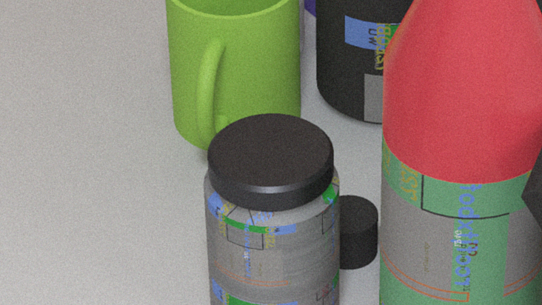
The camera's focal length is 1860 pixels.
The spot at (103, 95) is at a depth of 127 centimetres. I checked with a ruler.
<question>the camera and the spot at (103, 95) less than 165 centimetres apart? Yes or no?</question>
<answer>Yes</answer>
